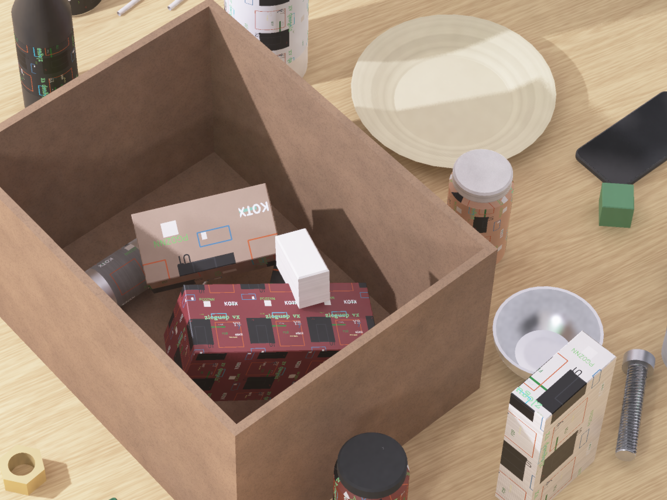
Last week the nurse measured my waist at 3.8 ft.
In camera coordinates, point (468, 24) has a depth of 7.7 ft.
